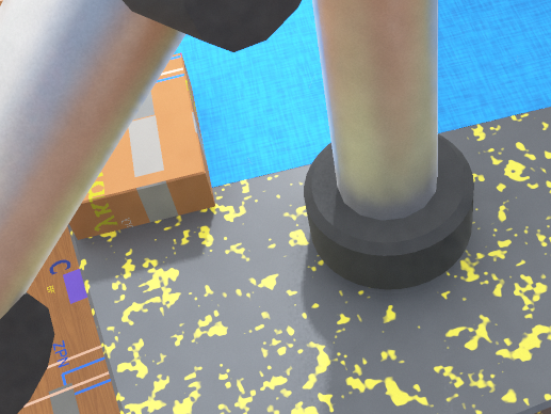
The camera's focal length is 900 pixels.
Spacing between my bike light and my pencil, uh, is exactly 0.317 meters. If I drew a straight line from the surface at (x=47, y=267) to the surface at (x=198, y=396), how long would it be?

0.862 meters

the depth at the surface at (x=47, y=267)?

1.206 meters

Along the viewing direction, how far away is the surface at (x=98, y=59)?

0.211 meters

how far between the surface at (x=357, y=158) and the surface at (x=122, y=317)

0.139 meters

